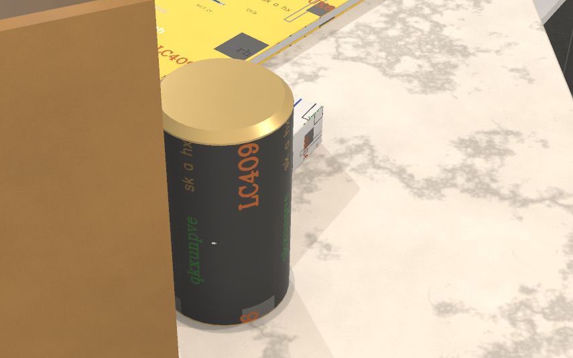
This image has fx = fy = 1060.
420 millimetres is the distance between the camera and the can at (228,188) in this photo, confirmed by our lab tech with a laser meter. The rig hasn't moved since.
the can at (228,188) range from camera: 420 millimetres
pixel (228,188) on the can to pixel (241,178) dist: 7 millimetres
